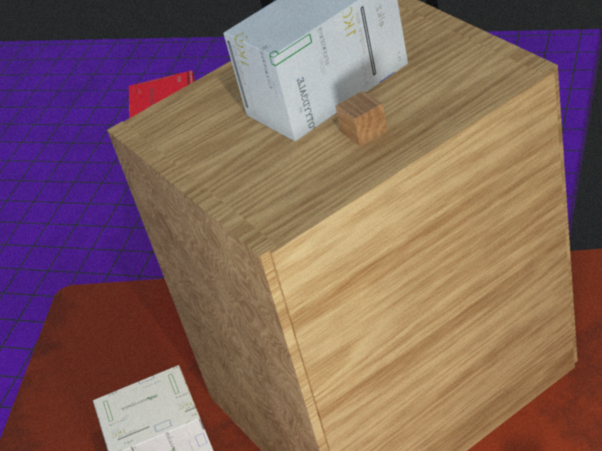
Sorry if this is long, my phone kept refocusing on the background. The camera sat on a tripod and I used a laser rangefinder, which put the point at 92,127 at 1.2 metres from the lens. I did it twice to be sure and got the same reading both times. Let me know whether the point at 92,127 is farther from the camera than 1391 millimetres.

No

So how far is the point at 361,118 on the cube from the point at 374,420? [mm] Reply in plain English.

Straight-line distance, the point at 361,118 on the cube to the point at 374,420: 197 millimetres.

